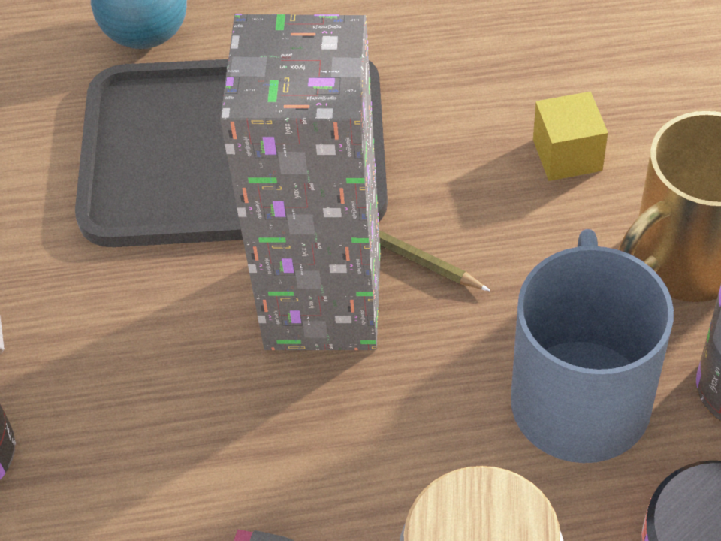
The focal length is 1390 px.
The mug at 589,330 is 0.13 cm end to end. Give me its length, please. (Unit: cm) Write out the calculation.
0.13 cm can't be right, so I'll go by the picture.
Distance from the camera: about 81.3 cm
Opposite edges: (560, 458), (610, 248)
Size in the image = sqrt((610 - 560)^2 + (458 - 248)^2) = 216 px
True size = distance from the camera * size in the image / focal length = 81.3 * 216 / 1390 = 12.6 cm
